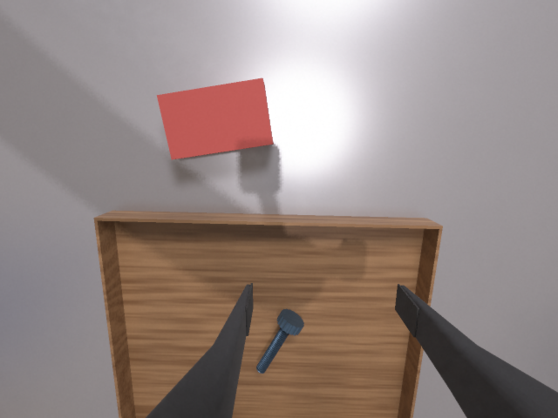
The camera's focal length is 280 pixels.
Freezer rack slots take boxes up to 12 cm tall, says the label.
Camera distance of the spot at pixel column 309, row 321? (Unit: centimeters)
About 27.3 cm.
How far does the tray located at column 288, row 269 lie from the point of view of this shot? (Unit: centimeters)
About 26.1 cm.
